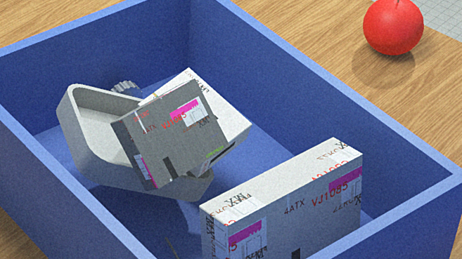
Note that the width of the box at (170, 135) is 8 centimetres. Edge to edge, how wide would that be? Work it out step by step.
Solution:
True size ≈ 8.0 cm (from the question)
Answer: 8.0 cm
